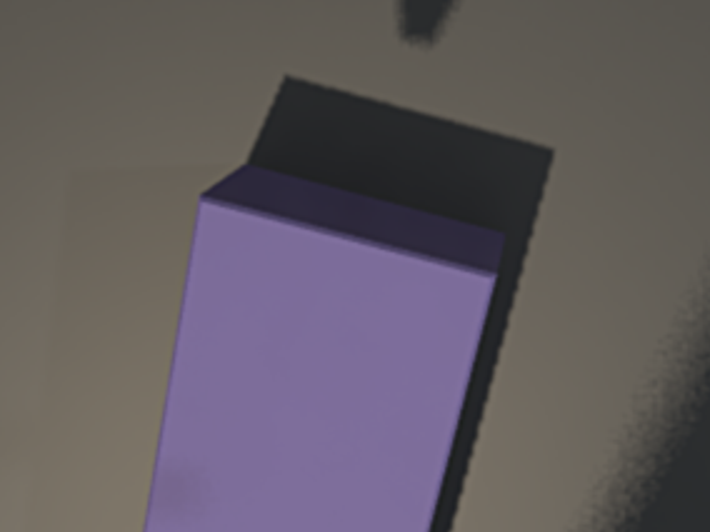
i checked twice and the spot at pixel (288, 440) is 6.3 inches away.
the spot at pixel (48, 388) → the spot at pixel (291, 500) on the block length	1.9 inches.
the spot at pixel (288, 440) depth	6.3 inches.
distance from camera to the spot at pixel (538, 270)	6.7 inches.
